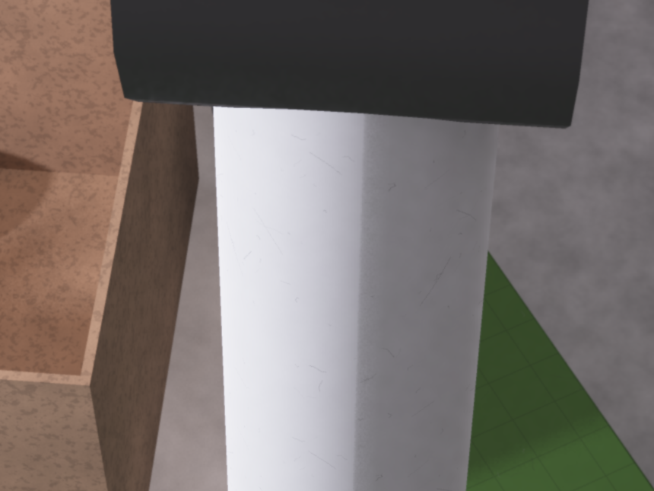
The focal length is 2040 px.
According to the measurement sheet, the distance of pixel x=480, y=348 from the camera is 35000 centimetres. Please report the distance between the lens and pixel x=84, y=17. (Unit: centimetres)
115 centimetres.

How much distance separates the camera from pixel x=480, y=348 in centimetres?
Roughly 118.9 centimetres. The 35000 centimetres figure must have the wrong number or unit.

